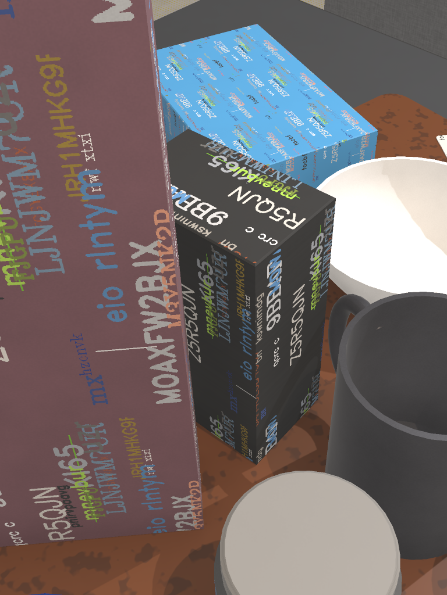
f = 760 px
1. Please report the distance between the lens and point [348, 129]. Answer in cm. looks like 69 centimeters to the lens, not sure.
56.3 centimeters
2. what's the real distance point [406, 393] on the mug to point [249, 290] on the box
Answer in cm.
14.2 centimeters
